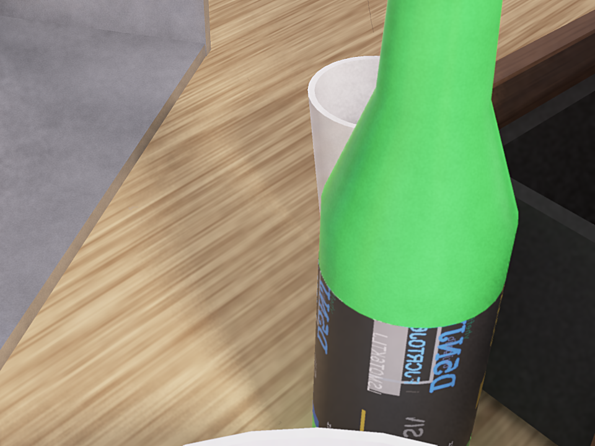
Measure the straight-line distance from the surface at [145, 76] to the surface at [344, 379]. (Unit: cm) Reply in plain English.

A string stretched from the surface at [145, 76] to the surface at [344, 379] would measure 34 cm.

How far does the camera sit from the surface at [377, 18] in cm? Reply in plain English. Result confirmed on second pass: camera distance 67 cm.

The depth of the surface at [377, 18] is 67 cm.

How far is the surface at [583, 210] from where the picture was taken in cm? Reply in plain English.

The camera sees the surface at [583, 210] at a depth of 44 cm.

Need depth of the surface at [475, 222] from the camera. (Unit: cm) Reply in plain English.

The surface at [475, 222] has a depth from the camera of 26 cm.

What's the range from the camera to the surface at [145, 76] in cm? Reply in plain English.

Measured from the camera, the surface at [145, 76] is 58 cm away.

